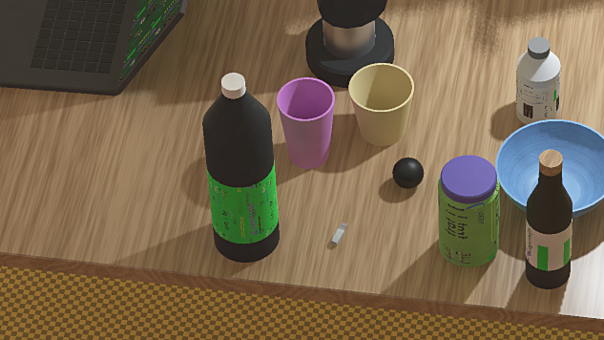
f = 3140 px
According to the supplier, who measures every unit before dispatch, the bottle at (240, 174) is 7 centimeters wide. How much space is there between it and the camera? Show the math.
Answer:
Real size ≈ 7.0 cm (from the question)
Edges: (207, 170), (274, 164)
Size in the image = sqrt((274 - 207)^2 + (170 - 164)^2) = 67 px
Distance = focal length * real size / size in the image = 3140 * 7.0 / 67 = 328.1 cm
